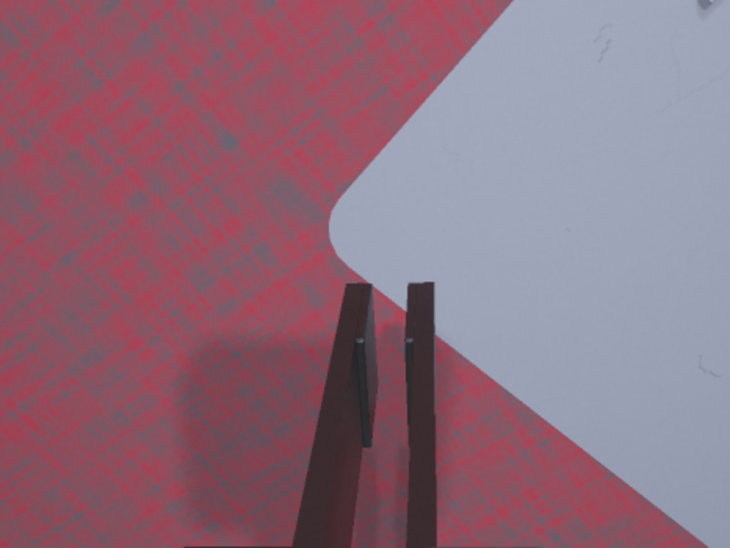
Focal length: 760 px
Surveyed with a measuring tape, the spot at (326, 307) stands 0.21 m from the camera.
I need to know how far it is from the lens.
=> 0.21 m
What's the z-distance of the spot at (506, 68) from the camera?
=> 0.176 m
